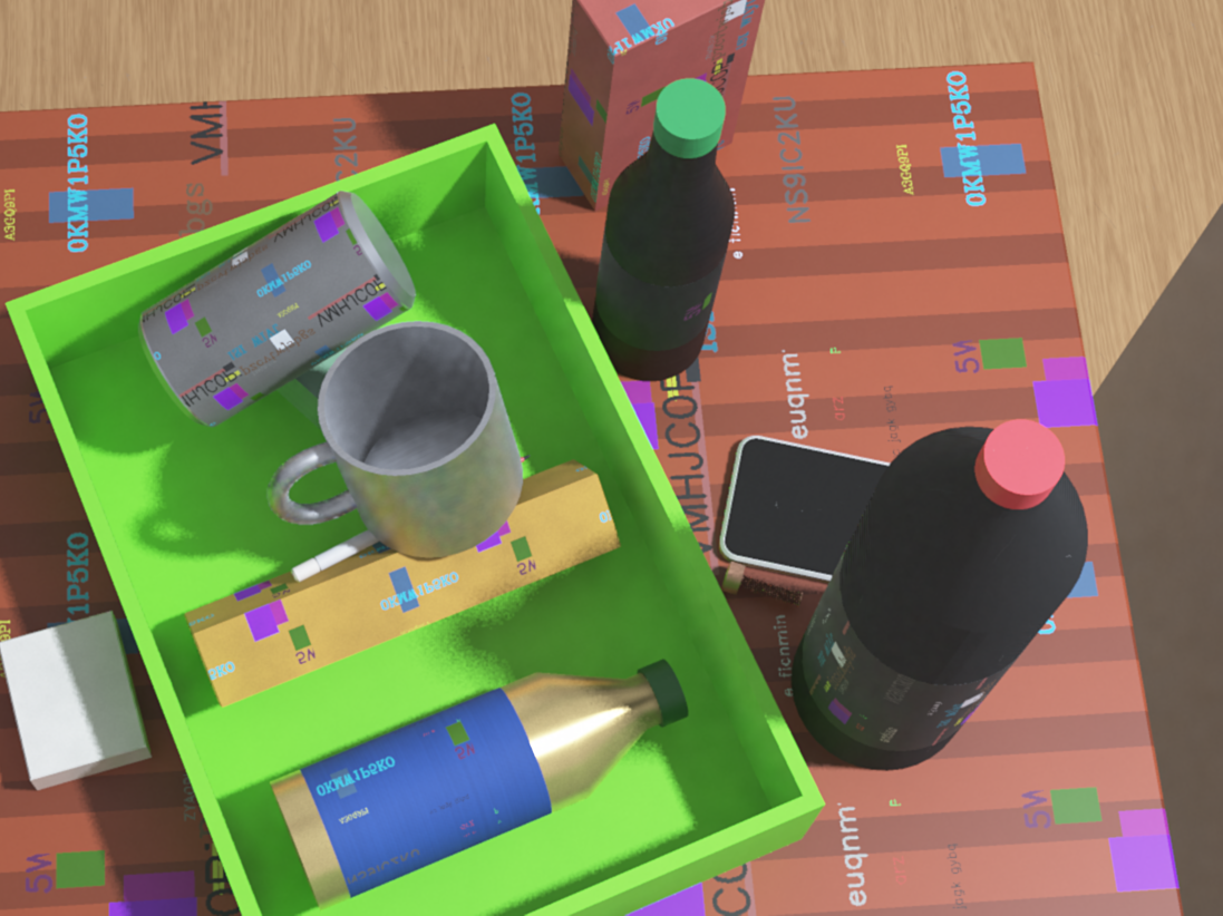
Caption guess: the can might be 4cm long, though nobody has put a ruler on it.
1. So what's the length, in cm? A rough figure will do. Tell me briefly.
About 13cm, I think.
